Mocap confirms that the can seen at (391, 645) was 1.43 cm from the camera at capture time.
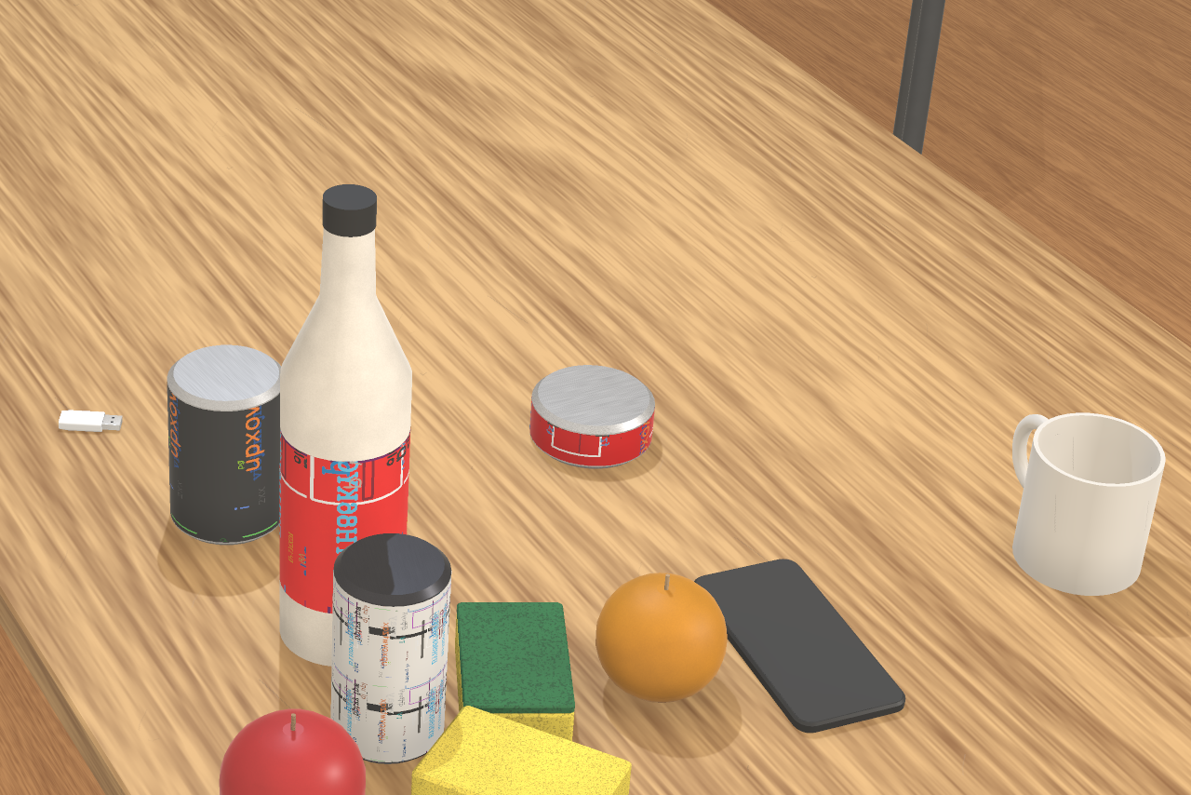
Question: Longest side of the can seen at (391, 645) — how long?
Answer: approx. 0.13 m

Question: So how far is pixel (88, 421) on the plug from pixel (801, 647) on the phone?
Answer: approx. 0.51 m

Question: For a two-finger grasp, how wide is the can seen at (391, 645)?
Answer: approx. 0.06 m

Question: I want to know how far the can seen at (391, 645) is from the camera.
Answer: I think there's been a mix-up: it looks like 1.43 m, not 1.43 cm.

